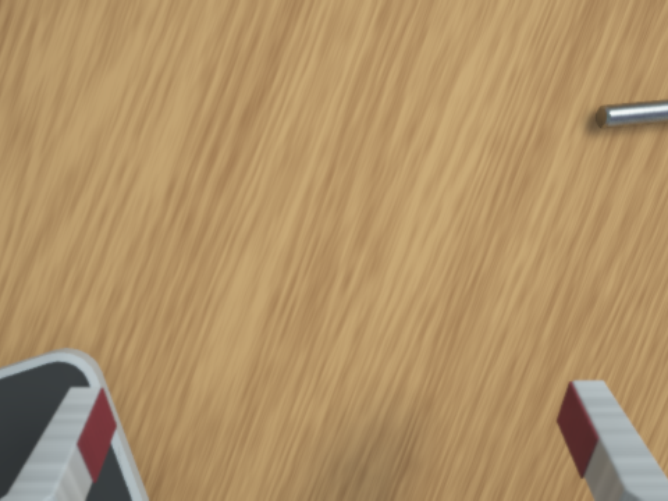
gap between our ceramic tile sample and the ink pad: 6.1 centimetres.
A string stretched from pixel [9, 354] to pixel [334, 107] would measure 11.7 centimetres.
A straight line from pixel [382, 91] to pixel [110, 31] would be 7.8 centimetres long.
